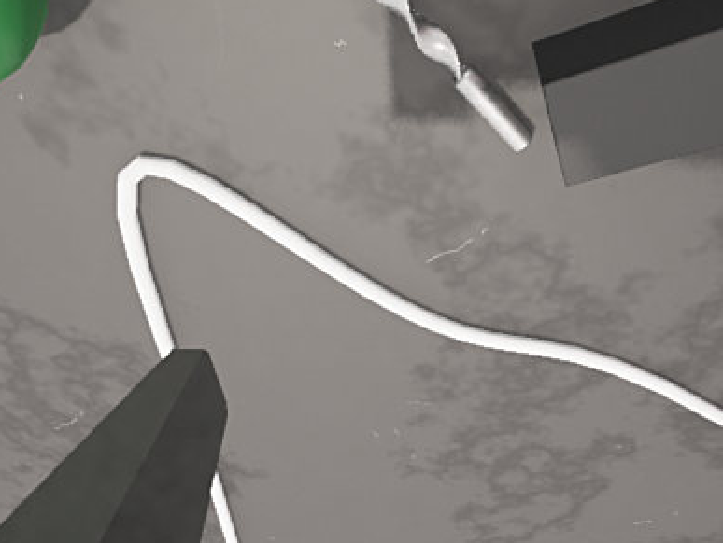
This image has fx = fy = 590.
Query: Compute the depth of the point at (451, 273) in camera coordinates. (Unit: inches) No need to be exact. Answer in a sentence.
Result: It's roughly 9 inches from the lens.
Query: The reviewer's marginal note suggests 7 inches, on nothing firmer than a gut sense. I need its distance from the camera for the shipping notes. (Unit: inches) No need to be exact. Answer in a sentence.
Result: I'd estimate 9 inches.
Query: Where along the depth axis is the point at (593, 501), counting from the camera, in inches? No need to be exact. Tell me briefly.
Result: Roughly 13 inches from the viewpoint.
